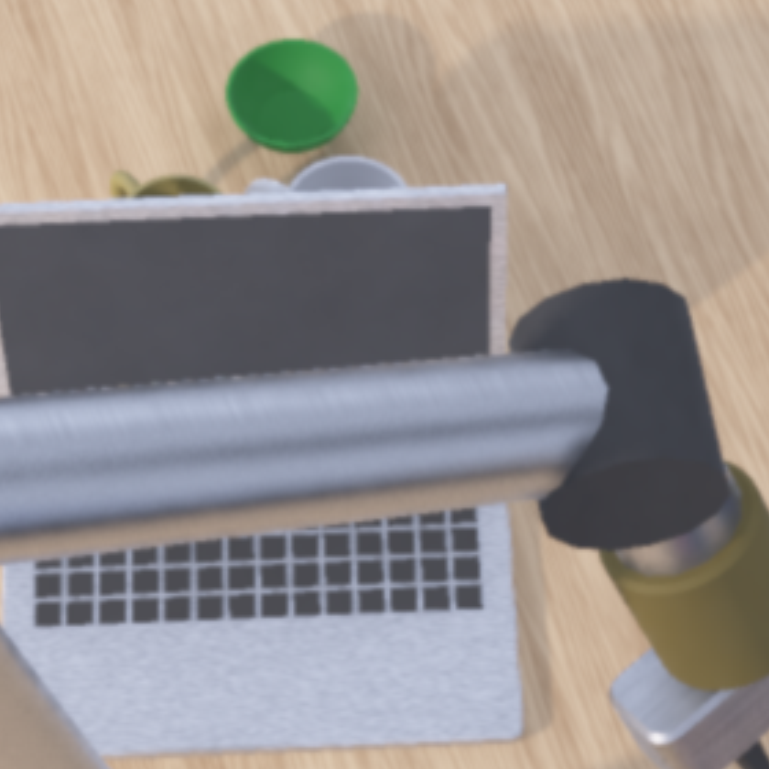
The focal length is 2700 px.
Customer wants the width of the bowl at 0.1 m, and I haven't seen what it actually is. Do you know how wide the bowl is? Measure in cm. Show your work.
Distance from the camera ≈ 174.6 cm
Edges: (226, 96), (355, 96)
Size in the image = 355 - 226 = 129 px
Physical size = distance from the camera × size in the image / focal length = 174.6 × 129 / 2700 = 8.3 cm
